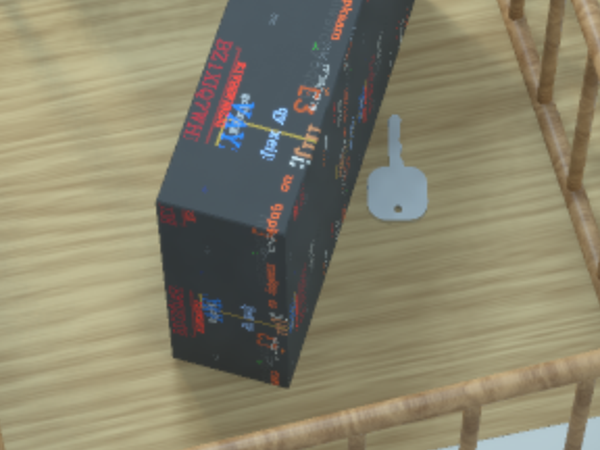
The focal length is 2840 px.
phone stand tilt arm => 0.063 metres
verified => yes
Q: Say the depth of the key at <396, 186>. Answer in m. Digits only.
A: 1.325
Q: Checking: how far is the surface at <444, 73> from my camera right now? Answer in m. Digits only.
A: 1.356
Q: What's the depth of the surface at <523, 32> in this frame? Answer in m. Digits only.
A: 1.352
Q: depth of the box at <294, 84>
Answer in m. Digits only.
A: 1.175
